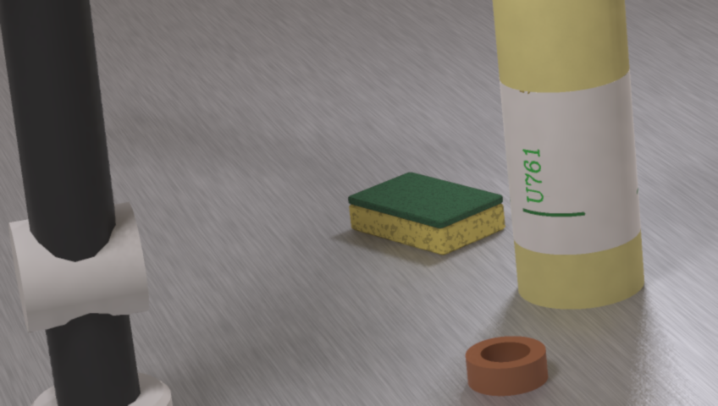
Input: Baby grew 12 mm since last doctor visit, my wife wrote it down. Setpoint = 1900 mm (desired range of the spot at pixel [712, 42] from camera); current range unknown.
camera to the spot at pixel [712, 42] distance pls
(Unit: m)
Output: 2.23 metres
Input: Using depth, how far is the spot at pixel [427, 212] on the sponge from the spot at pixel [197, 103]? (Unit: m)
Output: 0.47 metres
